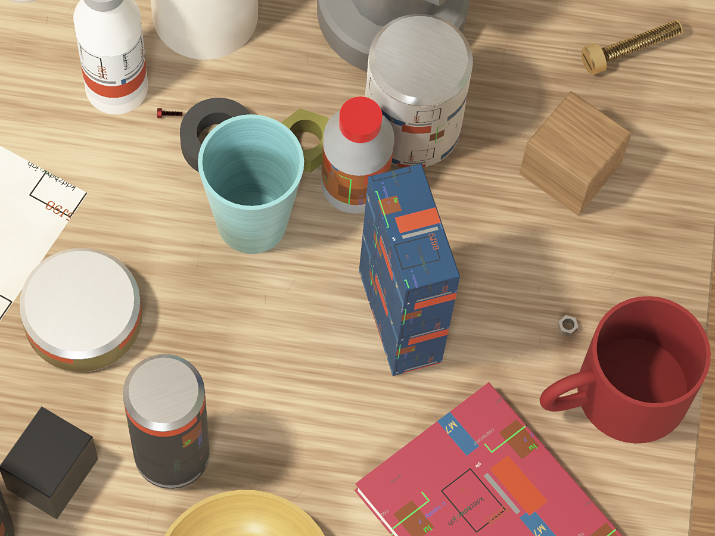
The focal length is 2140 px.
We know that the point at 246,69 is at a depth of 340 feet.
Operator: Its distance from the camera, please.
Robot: Roughly 5.3 feet. The 340 feet figure must have the wrong number or unit.
